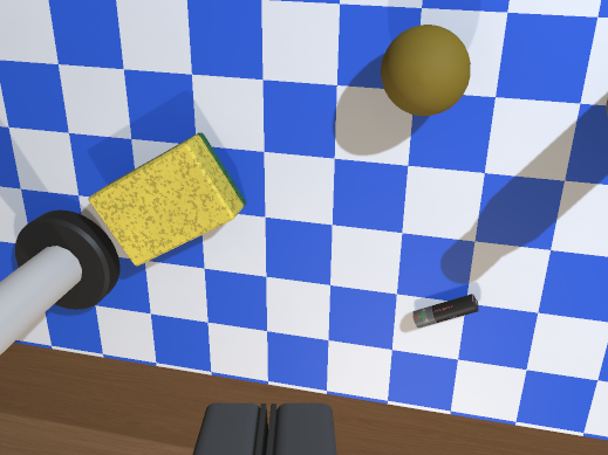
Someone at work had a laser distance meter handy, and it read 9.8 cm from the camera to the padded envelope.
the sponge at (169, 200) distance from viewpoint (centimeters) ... 47.1
